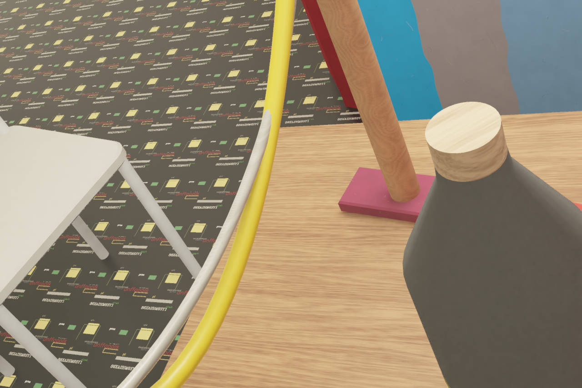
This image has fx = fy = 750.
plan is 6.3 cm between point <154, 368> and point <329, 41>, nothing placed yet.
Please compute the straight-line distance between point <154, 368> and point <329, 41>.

92.7 cm

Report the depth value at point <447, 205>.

31.2 cm

